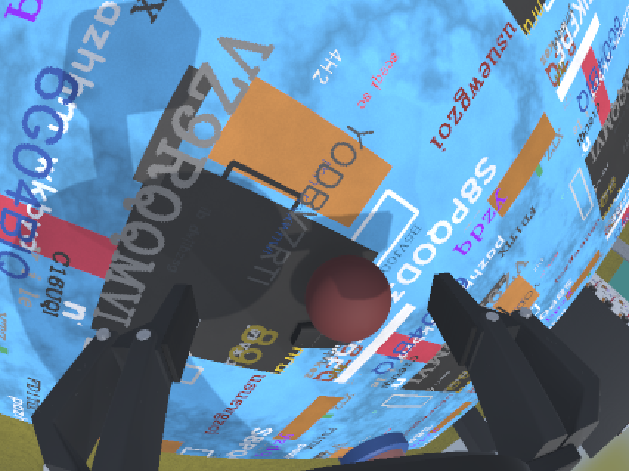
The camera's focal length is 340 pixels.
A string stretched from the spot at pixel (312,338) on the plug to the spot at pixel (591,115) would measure 27.6 centimeters.
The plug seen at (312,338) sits 19.8 centimeters from the camera.
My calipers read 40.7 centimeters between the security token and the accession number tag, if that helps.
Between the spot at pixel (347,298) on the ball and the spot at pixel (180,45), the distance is 12.4 centimeters.
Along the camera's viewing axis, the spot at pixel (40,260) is 12.3 centimeters out.
